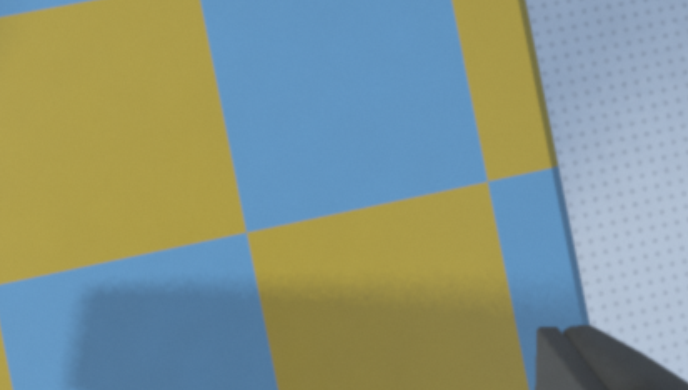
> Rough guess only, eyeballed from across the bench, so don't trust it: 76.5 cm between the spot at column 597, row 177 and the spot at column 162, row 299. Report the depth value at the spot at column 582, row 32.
104.1 cm
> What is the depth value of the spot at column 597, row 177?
104.5 cm
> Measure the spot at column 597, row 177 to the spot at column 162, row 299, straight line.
88 cm
